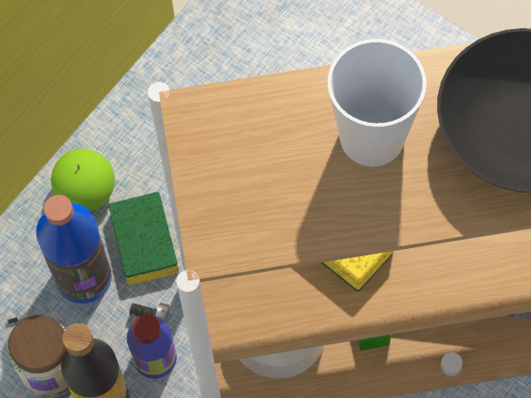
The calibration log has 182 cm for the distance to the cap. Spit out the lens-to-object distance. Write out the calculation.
Depth ≈ 182.0 cm (your figure)
Answer: 182.0 cm
